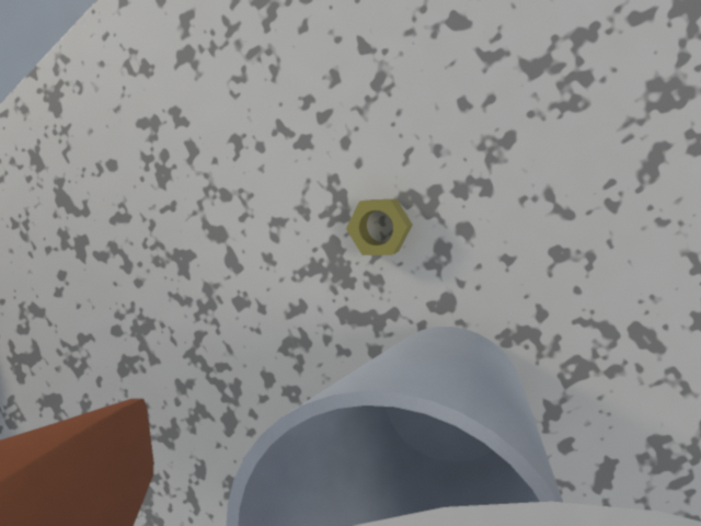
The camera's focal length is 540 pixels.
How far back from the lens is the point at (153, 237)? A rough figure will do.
Around 23 cm.
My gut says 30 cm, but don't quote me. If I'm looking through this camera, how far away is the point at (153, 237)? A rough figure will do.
Depth: 23 cm.
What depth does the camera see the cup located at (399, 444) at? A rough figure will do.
It's 20 cm away.
